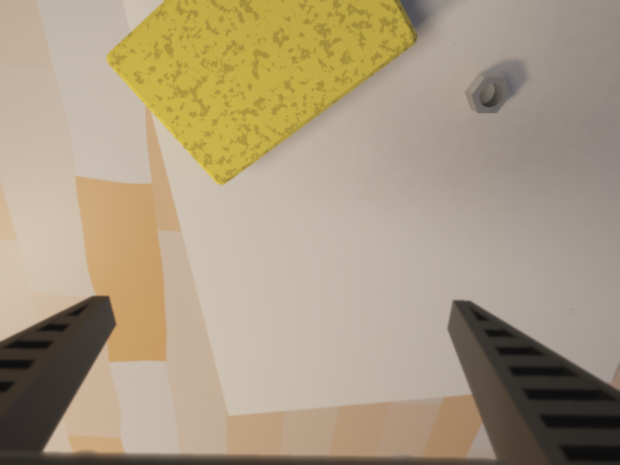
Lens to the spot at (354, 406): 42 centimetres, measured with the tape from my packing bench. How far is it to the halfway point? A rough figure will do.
21 centimetres.

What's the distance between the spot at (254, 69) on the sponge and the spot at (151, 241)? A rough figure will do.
16 centimetres.

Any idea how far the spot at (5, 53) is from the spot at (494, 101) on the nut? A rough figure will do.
31 centimetres.

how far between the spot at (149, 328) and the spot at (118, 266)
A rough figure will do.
7 centimetres.

